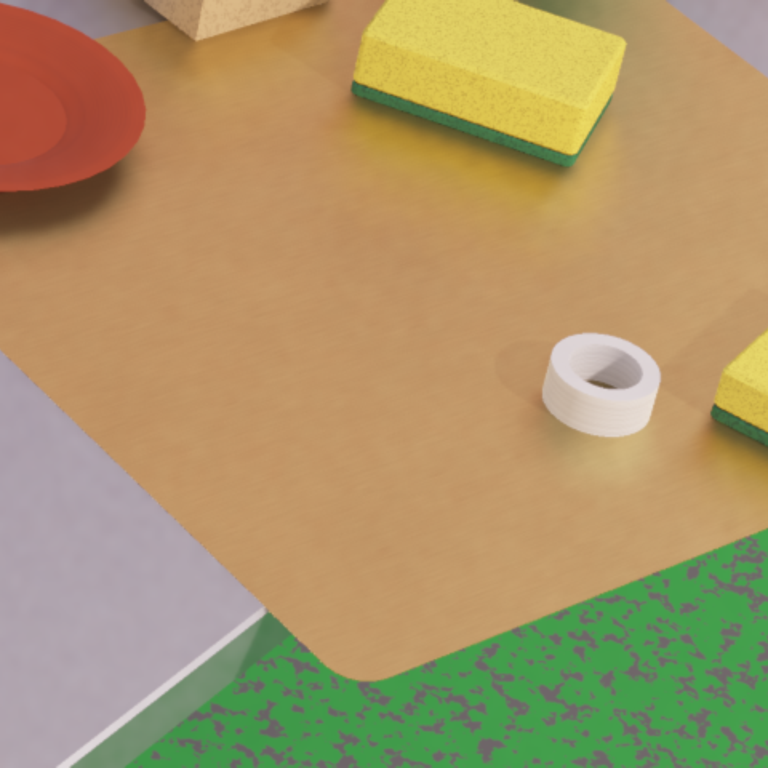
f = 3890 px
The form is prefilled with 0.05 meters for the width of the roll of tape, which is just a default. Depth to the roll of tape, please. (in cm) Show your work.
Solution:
Real size ≈ 4.6 cm
Endpoints: (547, 371), (653, 399)
Apparent size = sqrt((653 - 547)^2 + (399 - 371)^2) = 110 px
Distance from the camera = focal length * real size / apparent size = 3890 * 4.6 / 110 = 162.7 cm
